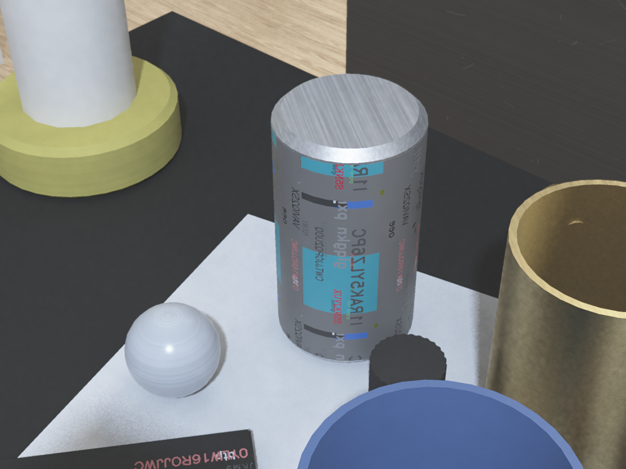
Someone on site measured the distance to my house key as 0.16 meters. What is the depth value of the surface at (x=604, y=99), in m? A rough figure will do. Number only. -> 0.8
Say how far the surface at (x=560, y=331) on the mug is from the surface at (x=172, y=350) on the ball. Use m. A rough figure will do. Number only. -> 0.17
